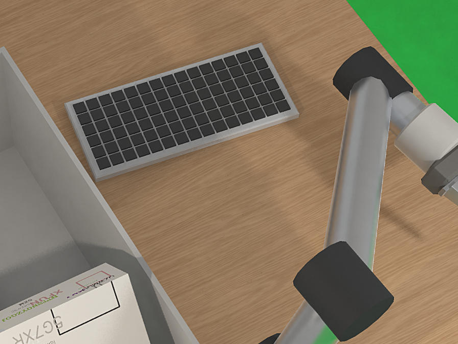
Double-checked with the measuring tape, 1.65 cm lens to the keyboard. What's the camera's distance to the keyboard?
Roughly 1.65 m. The 1.65 cm figure must have the wrong number or unit.
